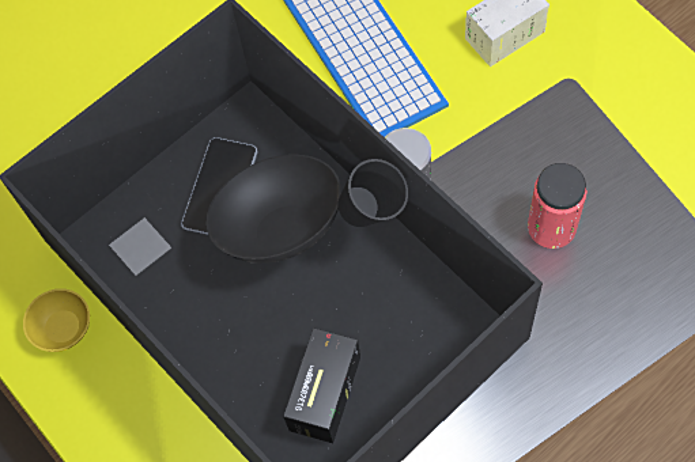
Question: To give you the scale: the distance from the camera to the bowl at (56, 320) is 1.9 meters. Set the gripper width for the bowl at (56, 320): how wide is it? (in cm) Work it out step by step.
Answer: Distance = 190.0 cm (given)
Edges: (32, 344), (80, 297)
Size in the image = √((80 - 32)² + (344 - 297)²) = 67 px
Focal length ≈ 1240 px
True size = distance × size in the image / focal length = 190.0 × 67 / 1240 = 10.3 cm
